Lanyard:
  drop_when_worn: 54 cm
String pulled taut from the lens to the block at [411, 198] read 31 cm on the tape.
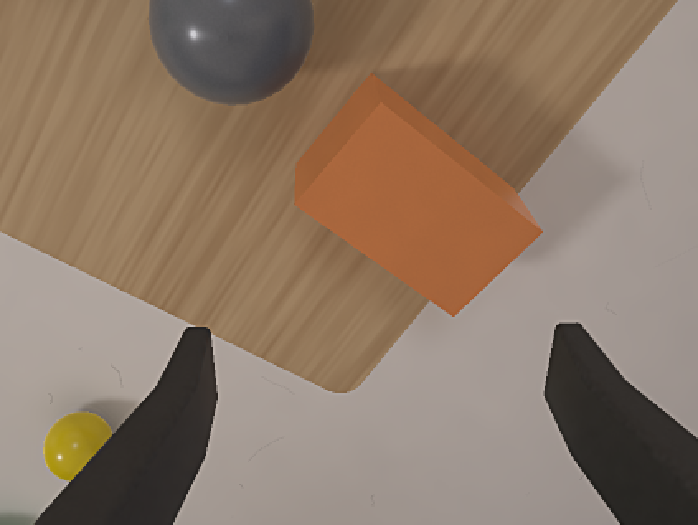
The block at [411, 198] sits 31 cm from the camera.
